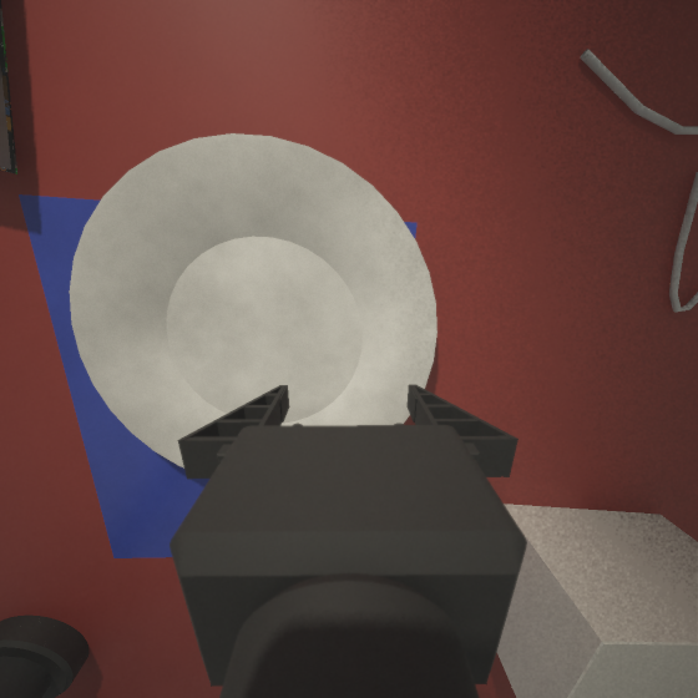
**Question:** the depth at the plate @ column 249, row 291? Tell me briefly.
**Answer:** 6.7in.

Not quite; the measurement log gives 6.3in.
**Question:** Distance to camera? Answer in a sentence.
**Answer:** That's given as 6.3in.

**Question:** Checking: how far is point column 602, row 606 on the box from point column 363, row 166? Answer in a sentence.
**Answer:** I get 11.5in.

